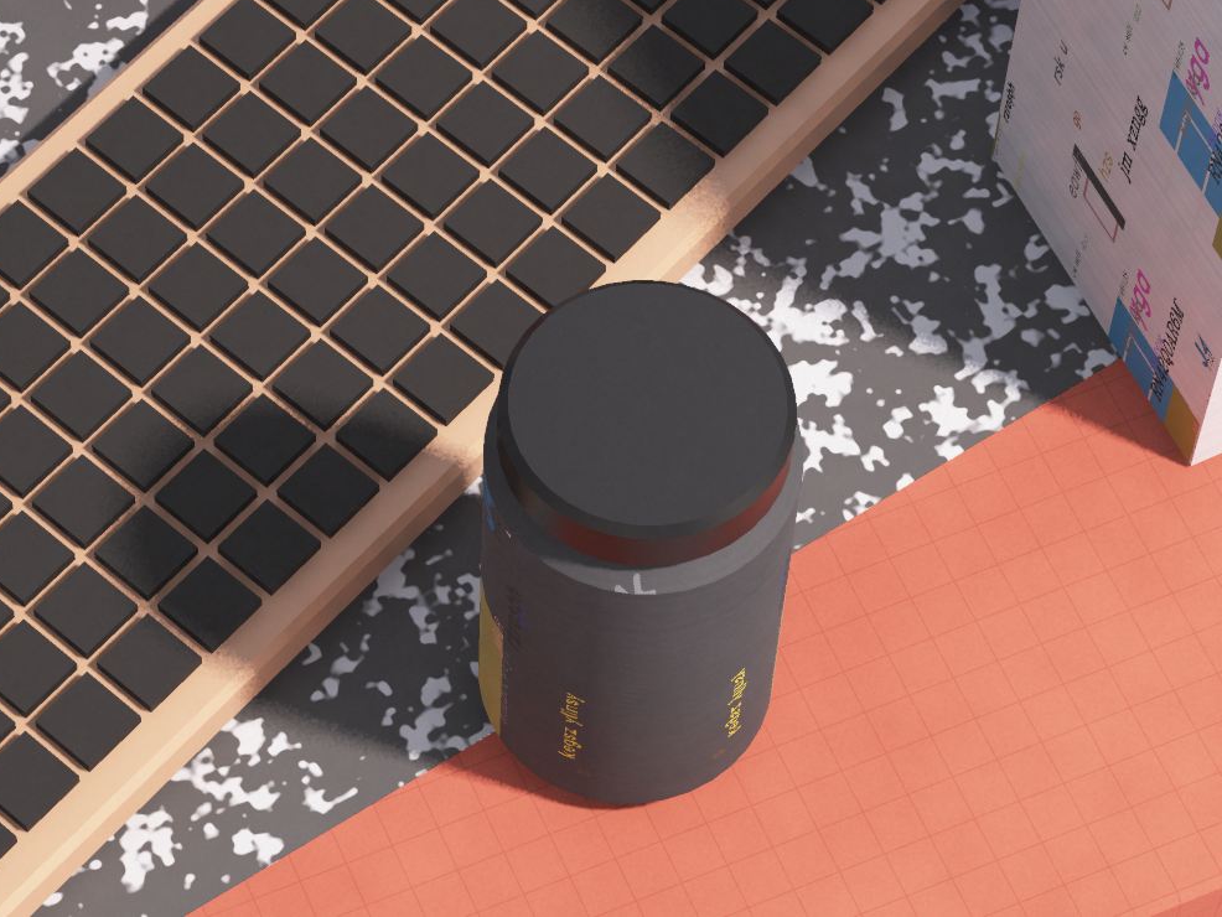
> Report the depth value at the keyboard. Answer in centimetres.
Depth: 106.4 centimetres.
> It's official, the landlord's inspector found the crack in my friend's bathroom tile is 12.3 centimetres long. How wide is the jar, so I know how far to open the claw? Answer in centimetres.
Somewhere near 6.2 centimetres.
